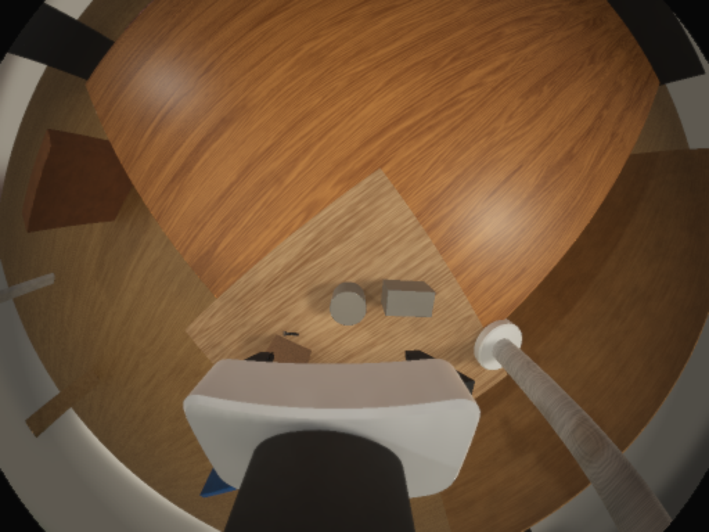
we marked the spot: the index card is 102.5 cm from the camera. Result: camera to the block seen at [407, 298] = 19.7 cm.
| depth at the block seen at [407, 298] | 19.7 cm. |
